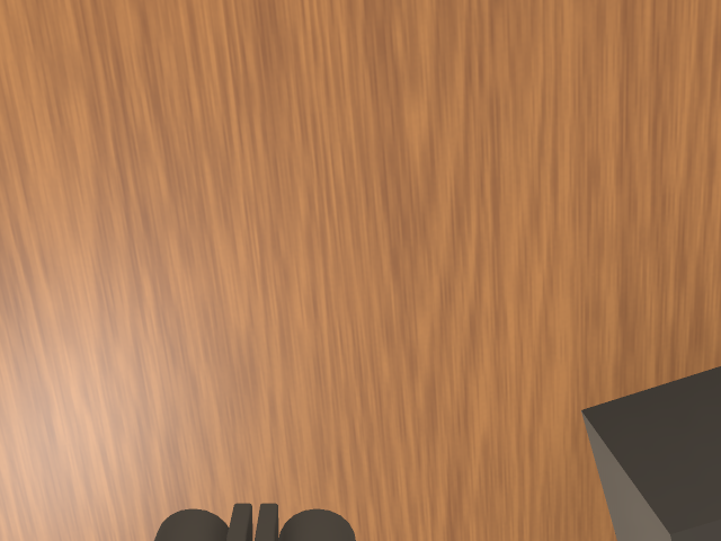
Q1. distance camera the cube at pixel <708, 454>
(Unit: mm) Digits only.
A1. 114

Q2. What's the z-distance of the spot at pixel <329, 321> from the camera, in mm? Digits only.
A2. 128

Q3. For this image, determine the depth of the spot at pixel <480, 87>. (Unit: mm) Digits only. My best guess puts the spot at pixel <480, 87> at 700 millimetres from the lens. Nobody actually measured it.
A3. 118

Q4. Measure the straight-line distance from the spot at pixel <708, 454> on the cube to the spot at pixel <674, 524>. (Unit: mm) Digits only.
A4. 16

